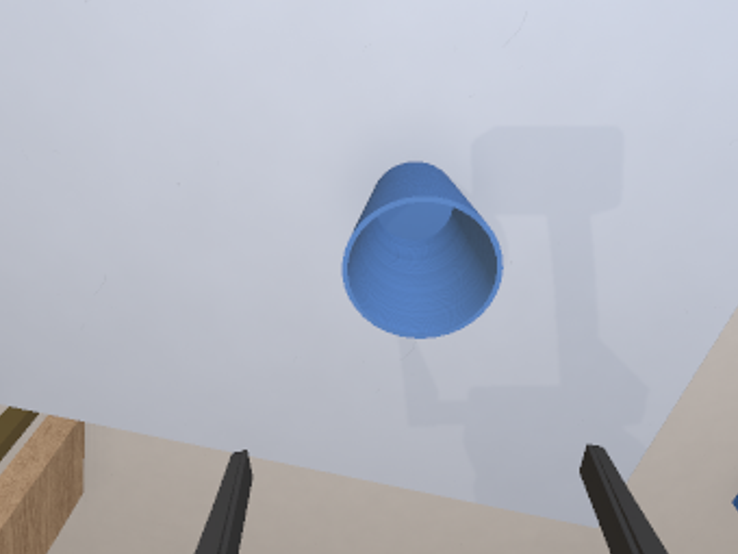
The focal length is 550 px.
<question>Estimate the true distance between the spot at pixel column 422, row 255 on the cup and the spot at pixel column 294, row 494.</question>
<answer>Around 146.6 cm</answer>
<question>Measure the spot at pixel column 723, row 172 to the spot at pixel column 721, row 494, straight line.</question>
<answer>Around 159.8 cm</answer>
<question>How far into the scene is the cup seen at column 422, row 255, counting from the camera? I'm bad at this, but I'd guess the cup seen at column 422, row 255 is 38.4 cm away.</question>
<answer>Around 37.6 cm</answer>
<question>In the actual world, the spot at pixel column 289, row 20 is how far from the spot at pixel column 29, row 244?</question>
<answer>Around 25.6 cm</answer>
